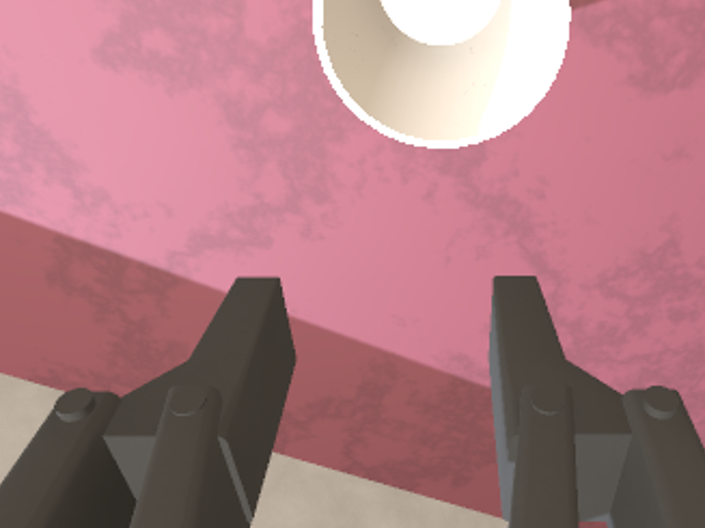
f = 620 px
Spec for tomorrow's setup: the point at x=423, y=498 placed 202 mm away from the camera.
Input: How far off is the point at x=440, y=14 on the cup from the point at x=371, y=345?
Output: 224 mm
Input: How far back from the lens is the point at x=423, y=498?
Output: 794 mm
